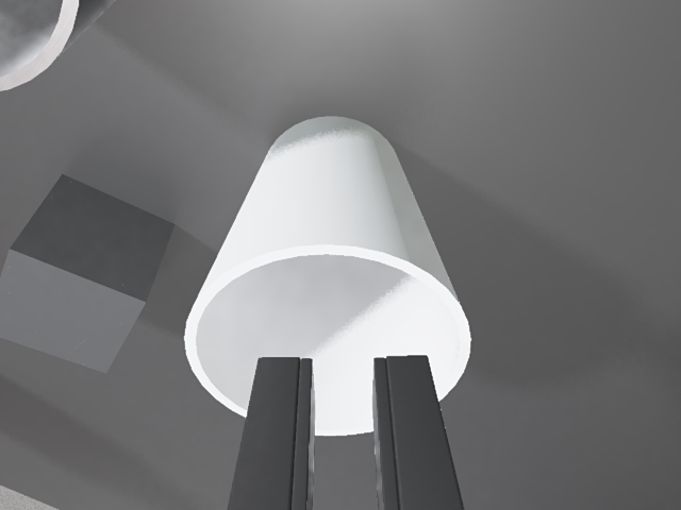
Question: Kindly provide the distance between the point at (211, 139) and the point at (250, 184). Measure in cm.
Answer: 2.5 cm

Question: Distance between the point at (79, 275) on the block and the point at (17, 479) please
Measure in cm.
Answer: 26.7 cm

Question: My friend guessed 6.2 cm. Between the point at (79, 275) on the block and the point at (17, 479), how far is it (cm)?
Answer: 26.7 cm

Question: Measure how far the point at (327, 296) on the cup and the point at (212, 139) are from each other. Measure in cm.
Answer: 7.7 cm

